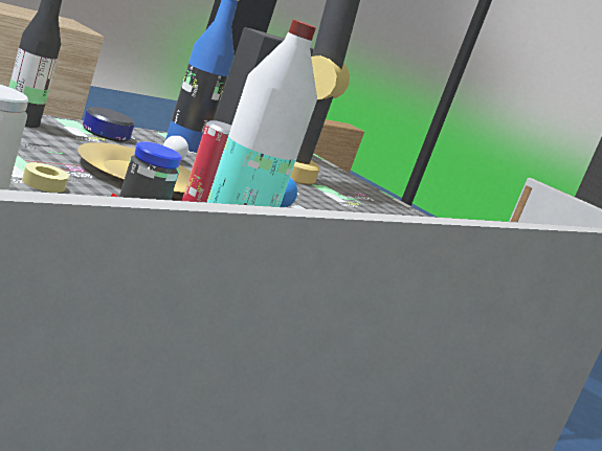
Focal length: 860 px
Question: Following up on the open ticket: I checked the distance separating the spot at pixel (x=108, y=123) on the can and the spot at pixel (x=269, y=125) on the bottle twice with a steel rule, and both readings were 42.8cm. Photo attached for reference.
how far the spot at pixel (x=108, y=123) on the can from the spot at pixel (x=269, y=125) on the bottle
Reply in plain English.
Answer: It comes to 42.8cm.

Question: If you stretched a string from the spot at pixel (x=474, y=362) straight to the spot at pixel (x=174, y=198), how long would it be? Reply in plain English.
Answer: 39.5cm

